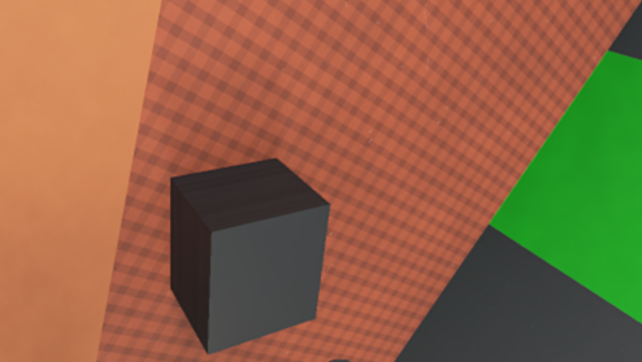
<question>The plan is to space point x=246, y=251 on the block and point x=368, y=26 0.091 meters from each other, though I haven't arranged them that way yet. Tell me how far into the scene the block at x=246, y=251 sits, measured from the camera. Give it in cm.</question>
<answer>Depth: 22 centimeters.</answer>
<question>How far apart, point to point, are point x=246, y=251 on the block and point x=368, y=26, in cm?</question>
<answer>It comes to 11.7 centimeters.</answer>
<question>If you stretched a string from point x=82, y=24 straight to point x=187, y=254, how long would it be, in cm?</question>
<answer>Straight line: 10.2 centimeters.</answer>
